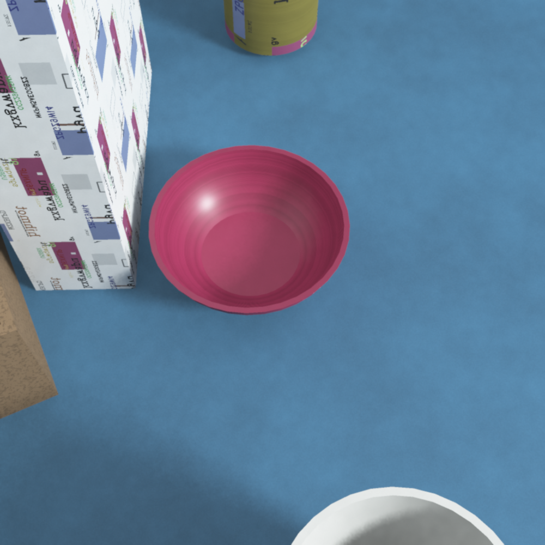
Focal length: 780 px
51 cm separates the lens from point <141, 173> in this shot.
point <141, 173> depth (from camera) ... 51 cm
